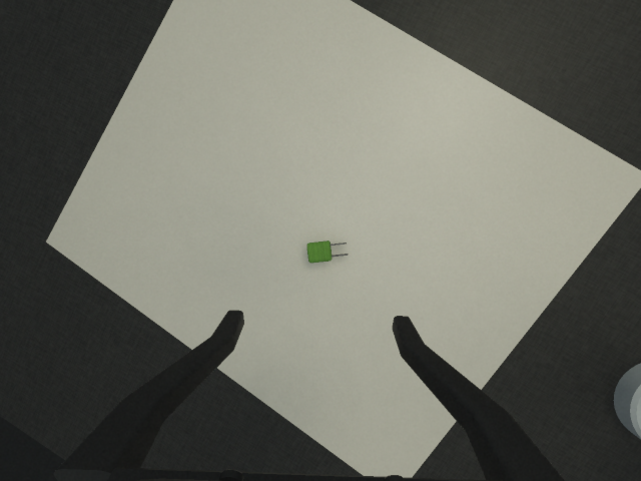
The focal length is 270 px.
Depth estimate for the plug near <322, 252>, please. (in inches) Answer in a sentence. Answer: The depth is 11.9 in.
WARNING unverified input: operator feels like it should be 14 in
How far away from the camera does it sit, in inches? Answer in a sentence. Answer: That's 11.9 in.
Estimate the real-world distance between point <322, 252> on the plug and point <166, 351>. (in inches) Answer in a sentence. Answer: It's about 9.6 in.
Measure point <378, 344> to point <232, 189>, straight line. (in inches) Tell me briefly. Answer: ~9.9 in
